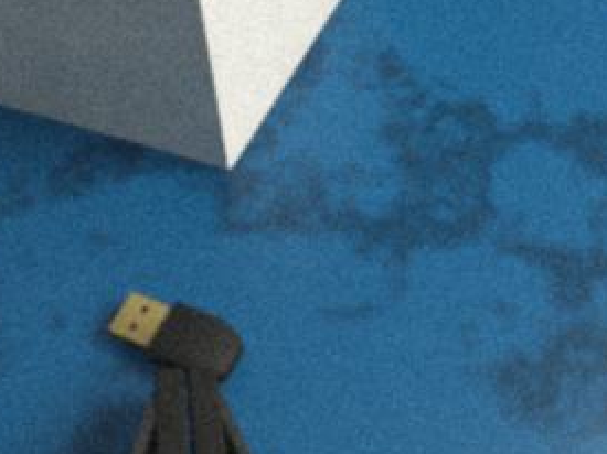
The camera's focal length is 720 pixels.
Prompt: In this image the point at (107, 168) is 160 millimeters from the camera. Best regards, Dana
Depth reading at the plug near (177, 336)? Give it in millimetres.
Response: 125 millimeters

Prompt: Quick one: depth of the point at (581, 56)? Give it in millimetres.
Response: 182 millimeters

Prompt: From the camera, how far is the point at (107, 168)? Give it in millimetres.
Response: 160 millimeters

